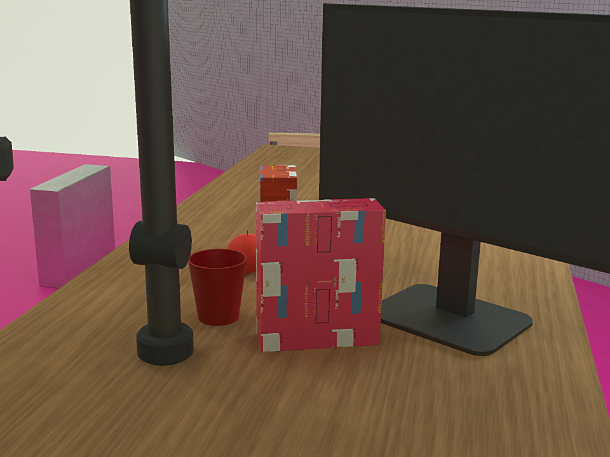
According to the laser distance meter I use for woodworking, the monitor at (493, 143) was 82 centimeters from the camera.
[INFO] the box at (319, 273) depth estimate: 81 centimeters.
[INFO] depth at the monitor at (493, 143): 82 centimeters.
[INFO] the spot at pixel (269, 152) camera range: 177 centimeters.
